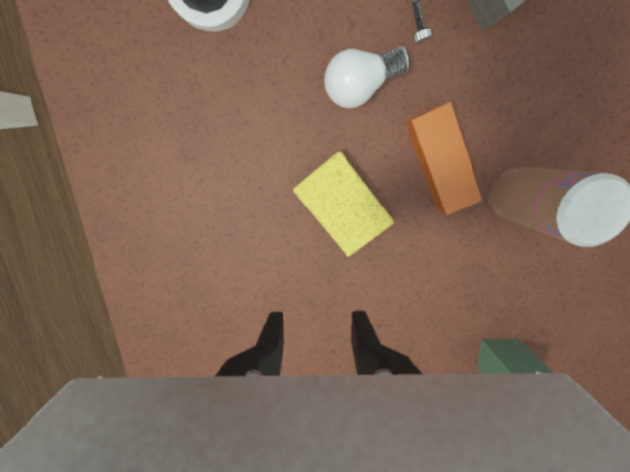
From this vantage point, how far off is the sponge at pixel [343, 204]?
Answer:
365 mm
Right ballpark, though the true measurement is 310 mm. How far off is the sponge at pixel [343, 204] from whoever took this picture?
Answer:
310 mm
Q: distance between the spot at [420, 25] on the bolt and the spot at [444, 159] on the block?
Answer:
123 mm
